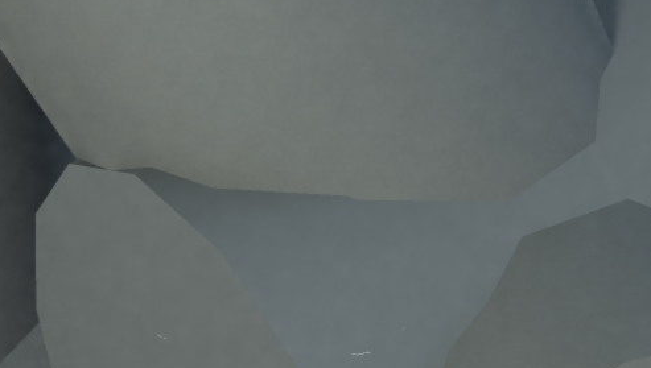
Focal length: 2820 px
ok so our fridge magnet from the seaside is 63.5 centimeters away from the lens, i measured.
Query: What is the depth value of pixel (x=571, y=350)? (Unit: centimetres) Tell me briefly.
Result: About 36.7 centimeters from the camera.
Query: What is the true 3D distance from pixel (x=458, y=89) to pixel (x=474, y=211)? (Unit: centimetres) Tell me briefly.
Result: Around 1.7 centimeters.
